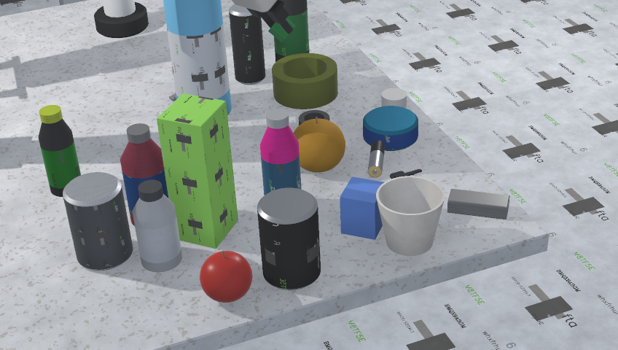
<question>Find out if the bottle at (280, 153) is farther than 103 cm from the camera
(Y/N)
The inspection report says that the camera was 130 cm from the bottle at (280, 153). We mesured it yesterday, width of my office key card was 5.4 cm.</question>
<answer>Y.</answer>
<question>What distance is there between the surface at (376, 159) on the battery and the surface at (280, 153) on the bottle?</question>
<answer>Straight line: 19 cm.</answer>
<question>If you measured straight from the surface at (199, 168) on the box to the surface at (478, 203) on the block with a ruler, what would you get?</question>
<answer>Straight line: 39 cm.</answer>
